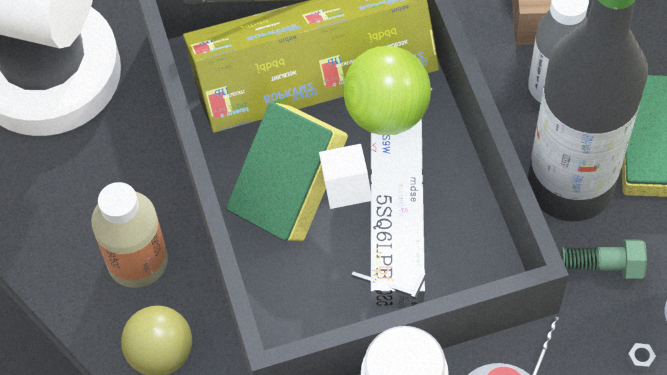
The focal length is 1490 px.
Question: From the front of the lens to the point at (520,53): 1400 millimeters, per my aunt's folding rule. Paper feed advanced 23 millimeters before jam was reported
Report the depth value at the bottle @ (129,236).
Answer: 1221 millimeters

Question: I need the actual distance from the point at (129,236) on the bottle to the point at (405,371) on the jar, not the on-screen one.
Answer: 264 millimeters

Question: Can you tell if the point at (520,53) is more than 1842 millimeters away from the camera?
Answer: No

